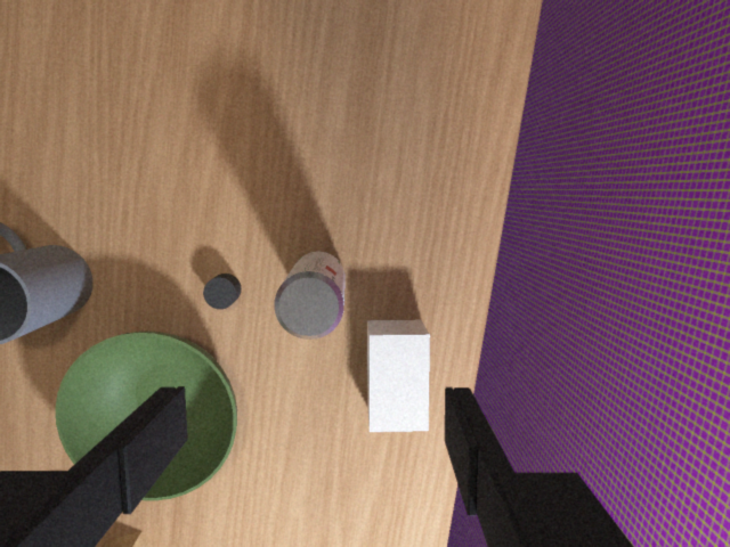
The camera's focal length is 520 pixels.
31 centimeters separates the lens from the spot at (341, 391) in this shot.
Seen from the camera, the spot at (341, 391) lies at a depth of 31 centimeters.
